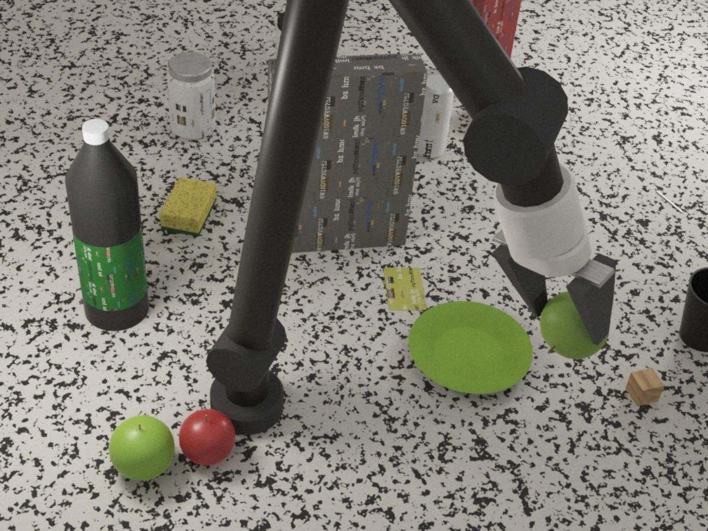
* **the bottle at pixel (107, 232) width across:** 0.3 feet
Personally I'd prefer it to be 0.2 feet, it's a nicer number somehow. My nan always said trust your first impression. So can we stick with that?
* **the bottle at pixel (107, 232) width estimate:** 0.3 feet
